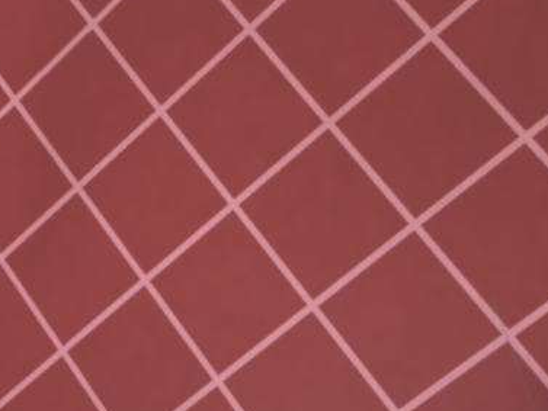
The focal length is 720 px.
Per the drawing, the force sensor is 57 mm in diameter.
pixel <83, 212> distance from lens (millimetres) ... 147
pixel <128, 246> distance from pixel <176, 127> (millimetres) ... 26
